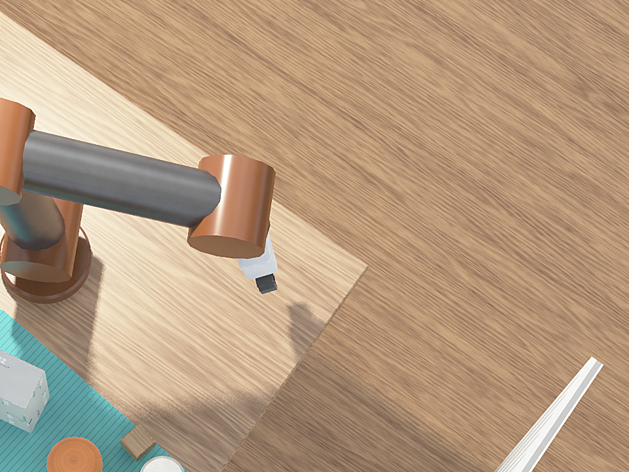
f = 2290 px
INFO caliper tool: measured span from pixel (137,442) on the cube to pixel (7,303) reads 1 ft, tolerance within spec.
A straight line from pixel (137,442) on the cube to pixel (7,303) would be 1 ft long.
